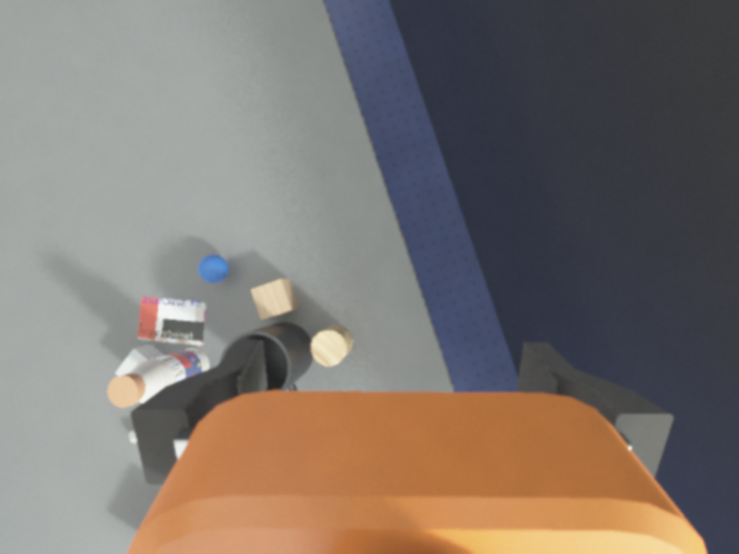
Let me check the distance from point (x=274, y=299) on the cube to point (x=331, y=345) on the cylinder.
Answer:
8.8 cm
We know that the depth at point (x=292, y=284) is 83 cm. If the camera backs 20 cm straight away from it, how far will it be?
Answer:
103 cm
